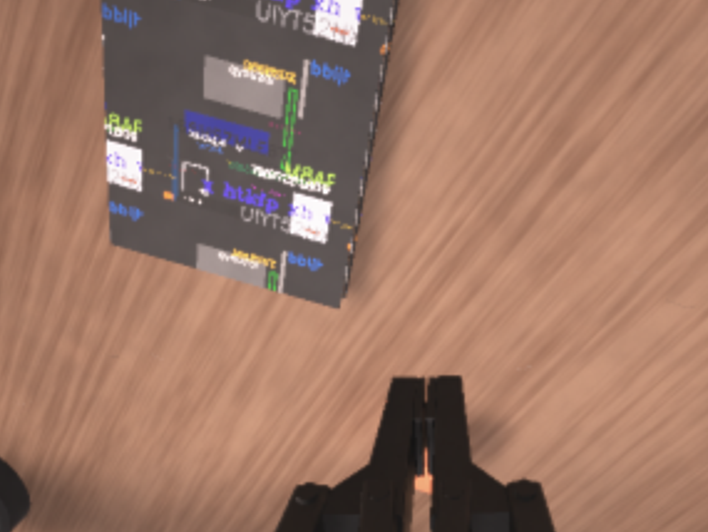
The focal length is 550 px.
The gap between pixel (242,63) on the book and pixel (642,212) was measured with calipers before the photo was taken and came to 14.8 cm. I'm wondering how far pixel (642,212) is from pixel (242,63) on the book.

14.8 cm

